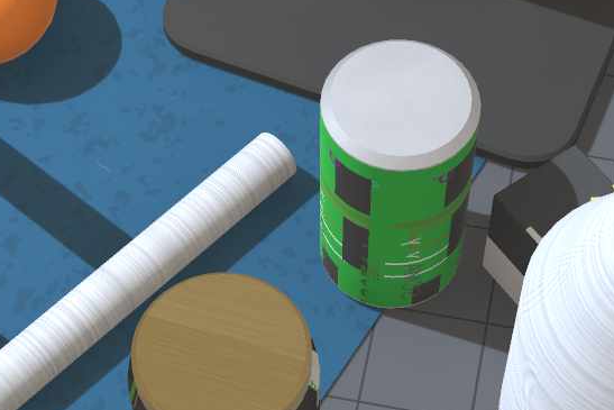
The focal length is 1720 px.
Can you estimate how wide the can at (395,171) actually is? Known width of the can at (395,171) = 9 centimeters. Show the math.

Real size = 9.0 cm, as given
Answer: 9.0 cm
